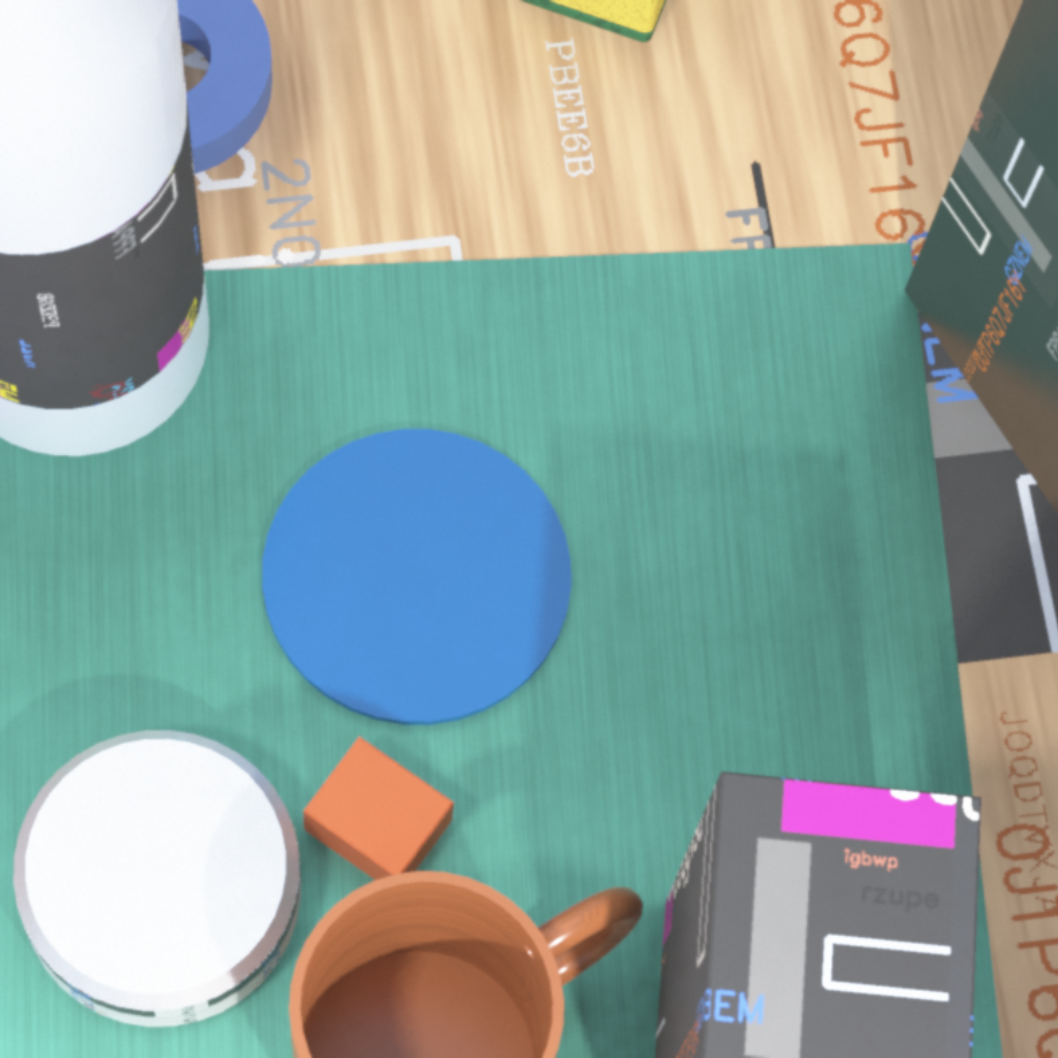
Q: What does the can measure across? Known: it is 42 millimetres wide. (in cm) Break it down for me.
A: Real span ≈ 4.2 cm, as given
So the width is 4.2 cm.
